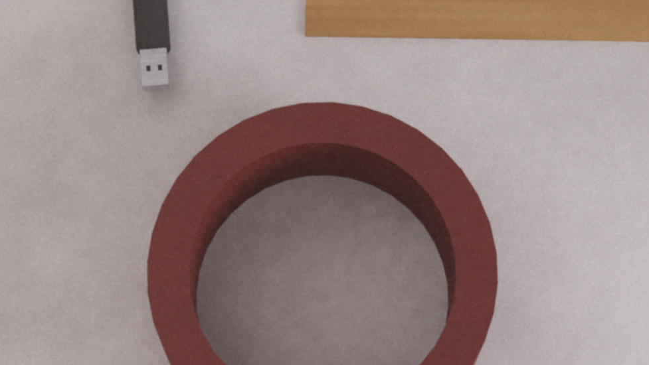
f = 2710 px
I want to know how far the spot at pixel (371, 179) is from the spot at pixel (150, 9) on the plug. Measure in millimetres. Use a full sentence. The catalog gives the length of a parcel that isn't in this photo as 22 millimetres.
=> Measured in 3D, the distance from the spot at pixel (150, 9) on the plug to the spot at pixel (371, 179) is 85 mm.
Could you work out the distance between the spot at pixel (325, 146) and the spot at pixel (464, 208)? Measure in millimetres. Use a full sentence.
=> The straight-line distance between the spot at pixel (325, 146) and the spot at pixel (464, 208) is 45 mm.
